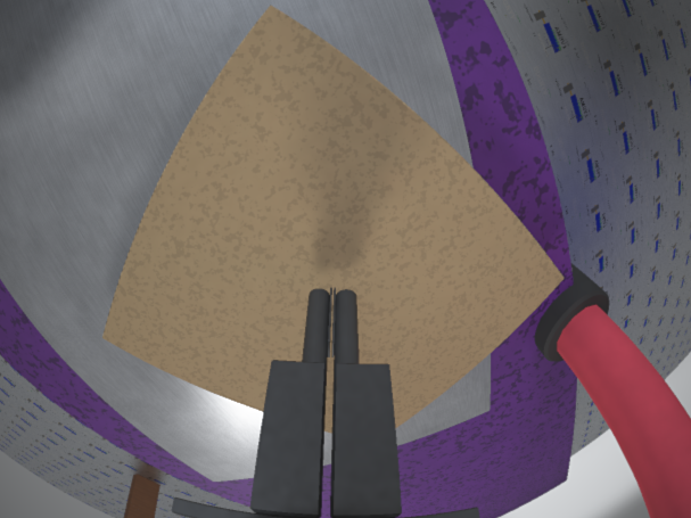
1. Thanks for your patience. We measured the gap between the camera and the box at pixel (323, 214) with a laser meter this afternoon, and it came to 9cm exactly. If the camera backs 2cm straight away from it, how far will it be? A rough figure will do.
11cm
